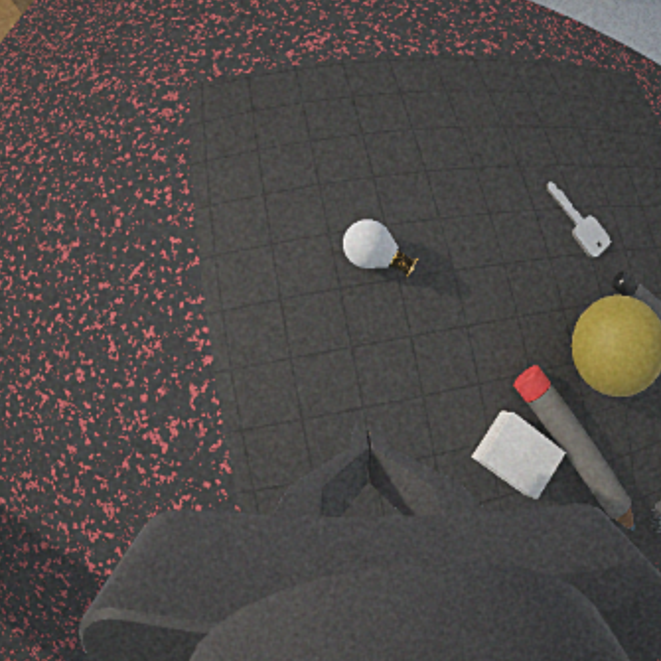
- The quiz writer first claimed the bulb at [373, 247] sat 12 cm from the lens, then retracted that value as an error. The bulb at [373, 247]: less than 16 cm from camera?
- No
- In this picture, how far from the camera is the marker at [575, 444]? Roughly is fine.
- About 21 cm
